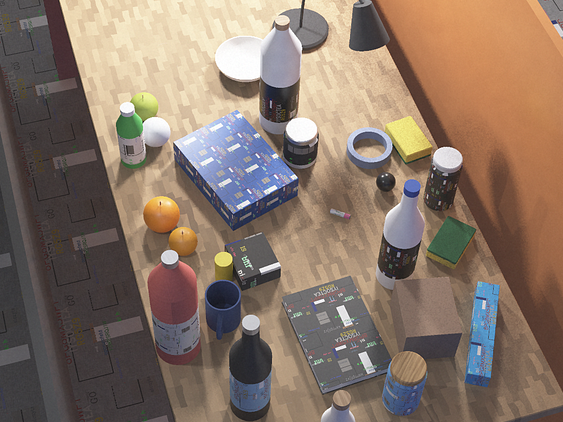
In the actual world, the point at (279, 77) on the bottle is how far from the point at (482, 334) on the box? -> approximately 0.68 meters
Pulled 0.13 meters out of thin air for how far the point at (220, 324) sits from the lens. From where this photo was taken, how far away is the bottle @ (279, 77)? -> approximately 2.31 meters
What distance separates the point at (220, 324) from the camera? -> approximately 2.08 meters
